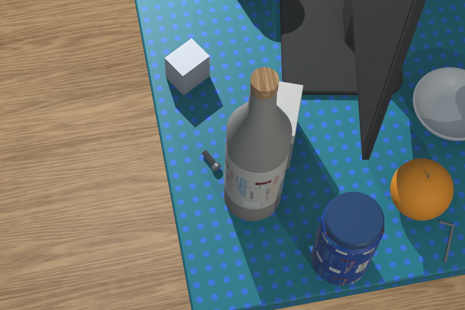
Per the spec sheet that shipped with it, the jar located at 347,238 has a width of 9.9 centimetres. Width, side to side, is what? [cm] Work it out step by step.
Physical size ~ 9.9 cm (as stated)
No estimate is needed, so the answer is 9.9 cm.
